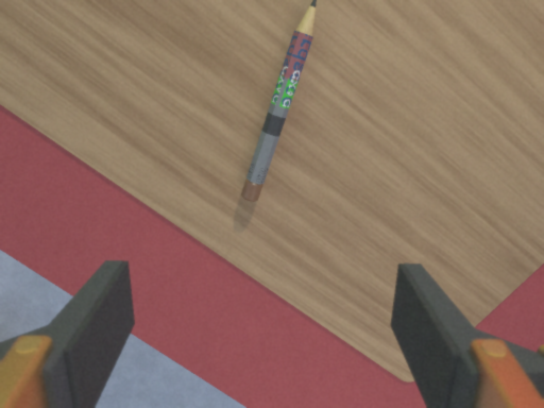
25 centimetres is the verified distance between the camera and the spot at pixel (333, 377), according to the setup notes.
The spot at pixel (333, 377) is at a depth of 25 centimetres.
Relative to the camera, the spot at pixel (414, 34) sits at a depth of 19 centimetres.
